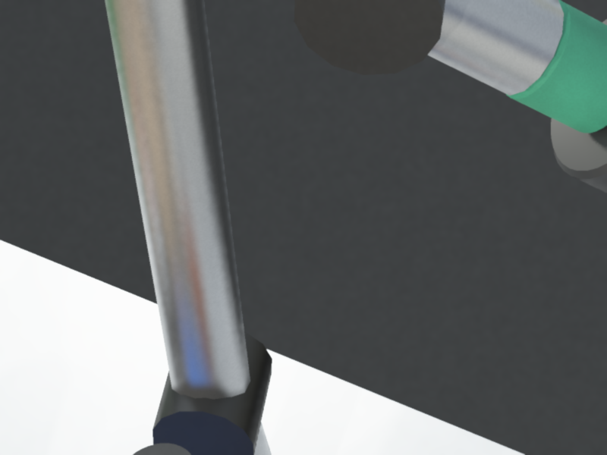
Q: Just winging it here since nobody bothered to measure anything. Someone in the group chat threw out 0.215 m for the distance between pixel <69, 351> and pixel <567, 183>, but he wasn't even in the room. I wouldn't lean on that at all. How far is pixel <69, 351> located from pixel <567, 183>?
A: About 1.205 m apart.
